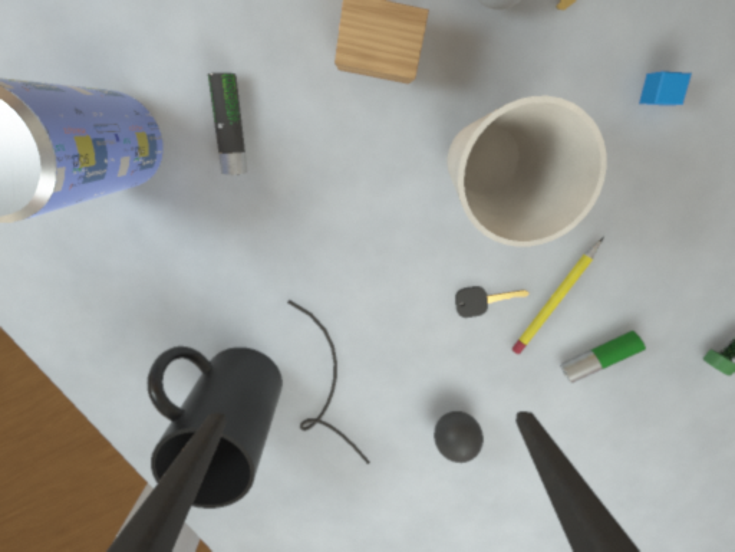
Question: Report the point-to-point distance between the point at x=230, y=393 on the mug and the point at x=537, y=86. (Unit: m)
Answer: around 0.306 m

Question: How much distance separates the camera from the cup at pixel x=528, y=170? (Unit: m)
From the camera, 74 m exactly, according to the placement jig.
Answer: I think there's been a mix-up: it looks like 0.295 m, not 74 m.

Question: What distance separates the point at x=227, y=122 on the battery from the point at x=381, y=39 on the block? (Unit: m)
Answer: around 0.114 m

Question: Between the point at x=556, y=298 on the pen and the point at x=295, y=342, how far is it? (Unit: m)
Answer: around 0.218 m

